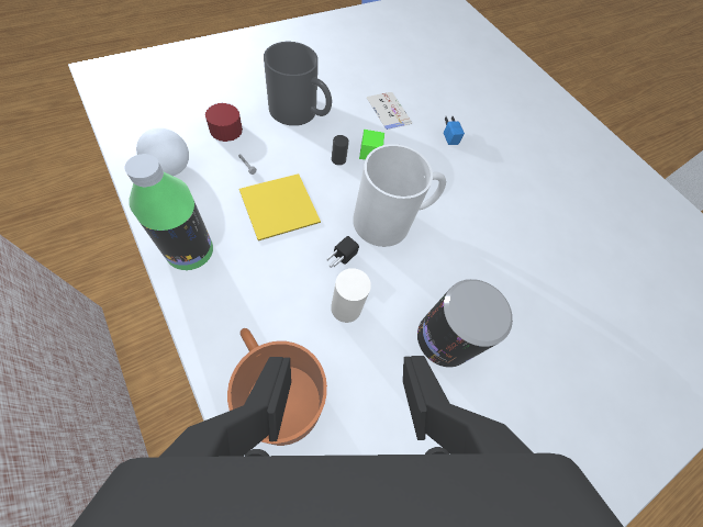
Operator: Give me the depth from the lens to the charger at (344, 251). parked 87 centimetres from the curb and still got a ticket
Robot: 48.7 centimetres
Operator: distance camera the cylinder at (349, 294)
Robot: 40.6 centimetres
